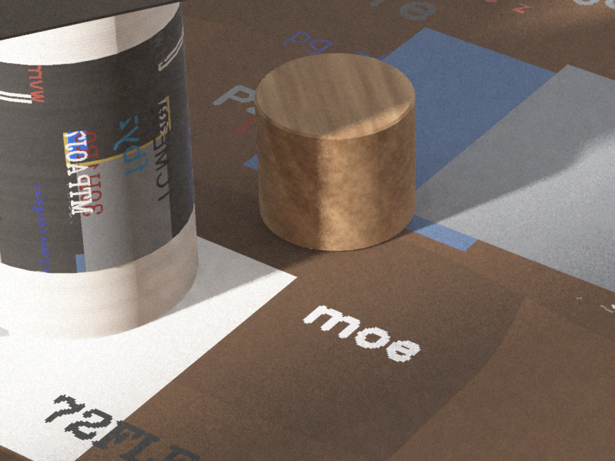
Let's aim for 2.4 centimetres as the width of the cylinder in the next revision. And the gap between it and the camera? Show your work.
Physical size ≈ 3.0 cm
Endpoints: (257, 154), (415, 150)
Apparent size = sqrt((415 - 257)^2 + (154 - 150)^2) = 158 px
Focal length ≈ 2460 px
Distance = focal length * physical size / apparent size = 2460 * 3.0 / 158 = 46.7 cm
